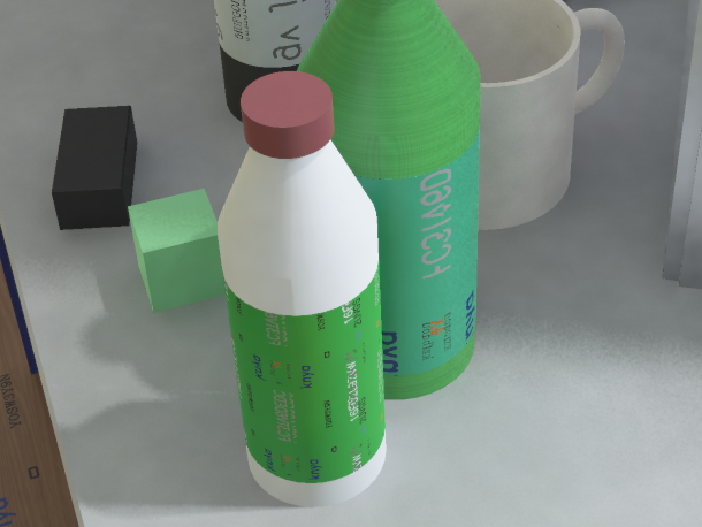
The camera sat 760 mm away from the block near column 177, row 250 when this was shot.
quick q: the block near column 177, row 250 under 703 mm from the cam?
no
